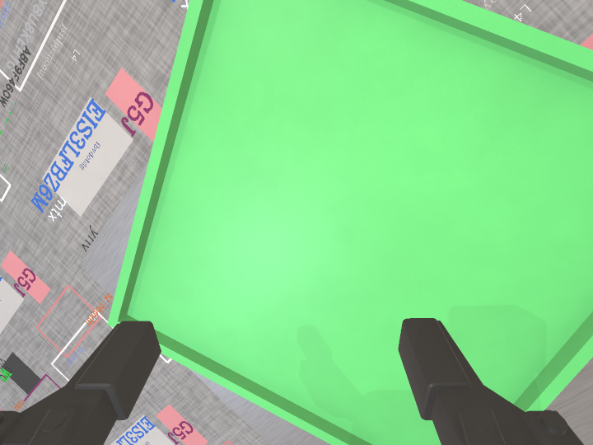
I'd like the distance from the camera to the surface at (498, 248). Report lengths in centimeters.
~17.8 cm
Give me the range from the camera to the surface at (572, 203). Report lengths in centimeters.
~16.5 cm
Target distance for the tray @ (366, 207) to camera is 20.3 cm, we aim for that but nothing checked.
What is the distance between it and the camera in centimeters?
~18.7 cm
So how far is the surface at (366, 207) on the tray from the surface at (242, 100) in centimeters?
~10 cm
